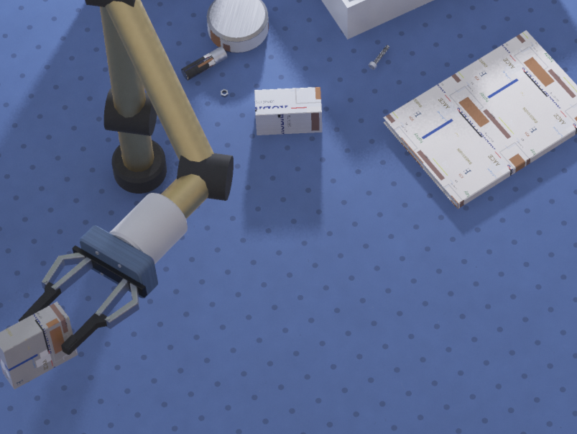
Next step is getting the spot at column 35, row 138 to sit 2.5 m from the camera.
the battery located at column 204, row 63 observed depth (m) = 3.1
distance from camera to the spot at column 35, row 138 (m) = 3.1
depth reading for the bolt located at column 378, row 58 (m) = 3.1
